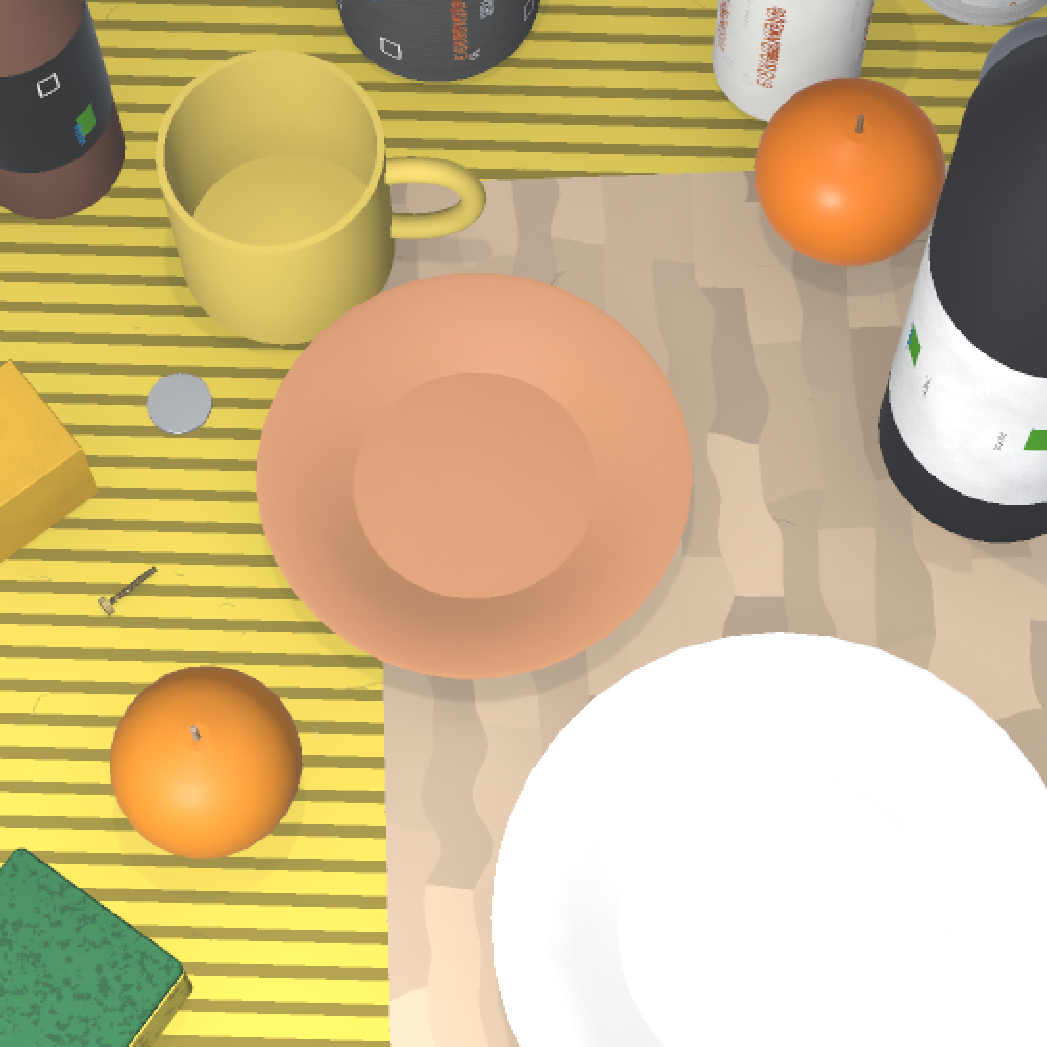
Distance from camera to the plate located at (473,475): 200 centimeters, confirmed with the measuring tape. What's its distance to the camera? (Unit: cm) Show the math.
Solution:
Distance from the camera = 200.0 cm (as stated)
No estimate is needed, so the answer is 200.0 cm.
